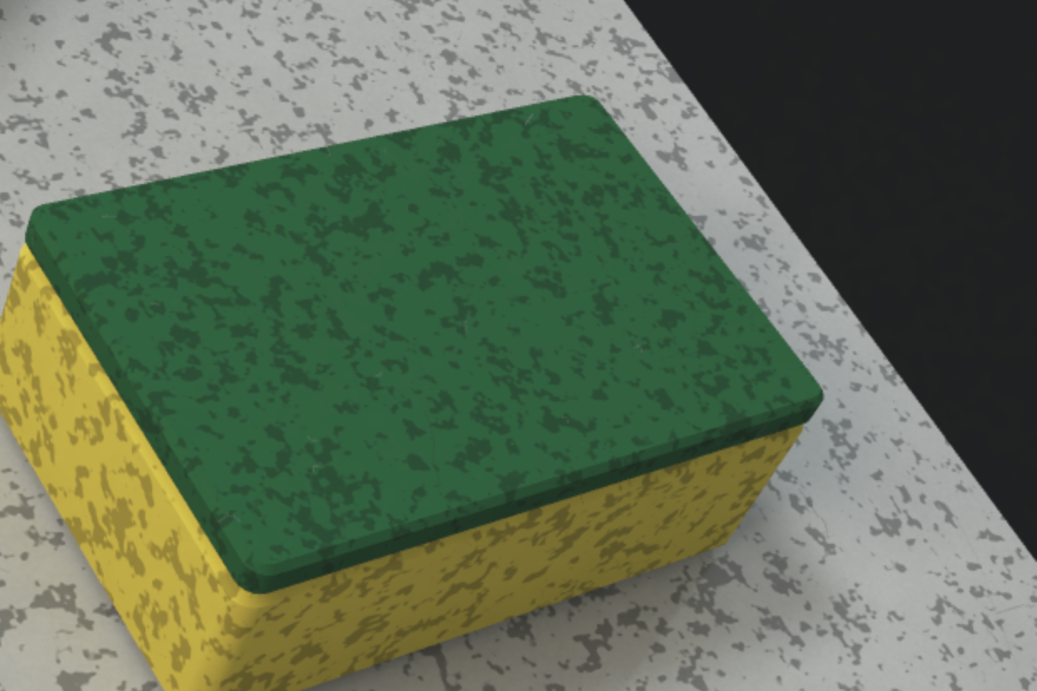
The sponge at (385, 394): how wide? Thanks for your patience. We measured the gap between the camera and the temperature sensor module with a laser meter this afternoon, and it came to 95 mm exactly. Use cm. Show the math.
Distance ≈ 35.9 cm
Opposite edges: (321, 148), (485, 626)
Span in the image = √((485 − 321)² + (626 − 148)²) = 505 px
Focal length ≈ 2520 px
Actual span = distance × span in the image / focal length = 35.9 × 505 / 2520 = 7.2 cm
